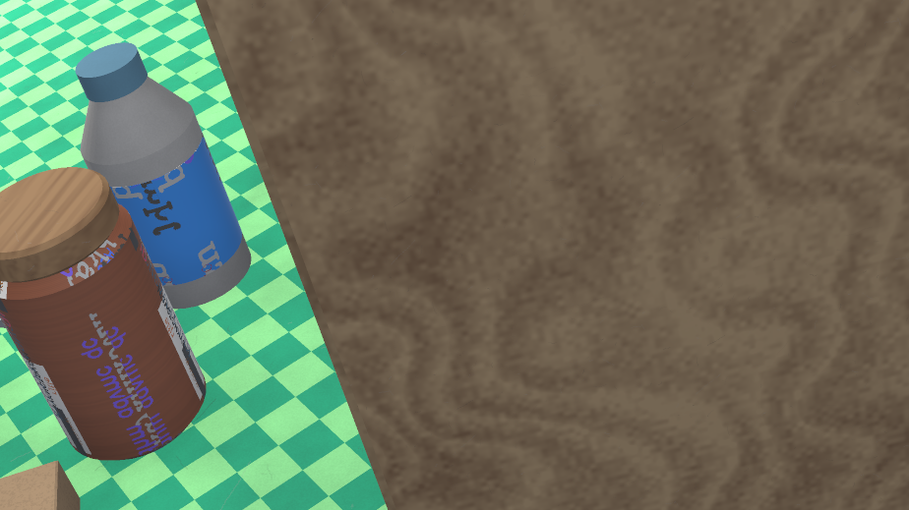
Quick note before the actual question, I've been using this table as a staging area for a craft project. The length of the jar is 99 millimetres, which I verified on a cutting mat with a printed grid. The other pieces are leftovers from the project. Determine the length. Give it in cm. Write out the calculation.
True size ≈ 9.9 cm (given)
So the length is 9.9 cm.
